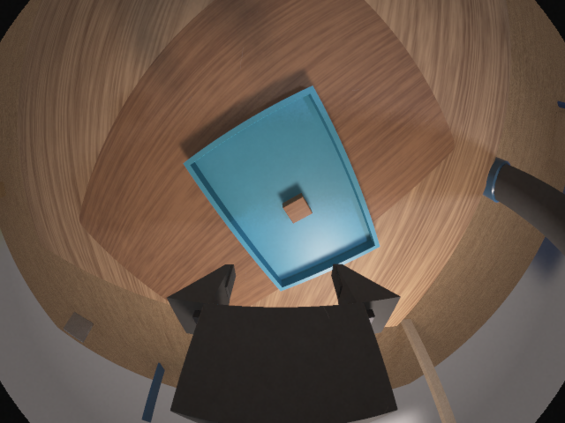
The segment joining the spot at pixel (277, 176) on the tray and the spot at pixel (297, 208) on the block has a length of 45 millimeters.
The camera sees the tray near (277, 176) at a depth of 245 millimeters.
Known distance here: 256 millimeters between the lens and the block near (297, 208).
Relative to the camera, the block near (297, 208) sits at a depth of 256 millimeters.
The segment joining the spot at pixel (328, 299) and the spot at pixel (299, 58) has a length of 392 millimeters.
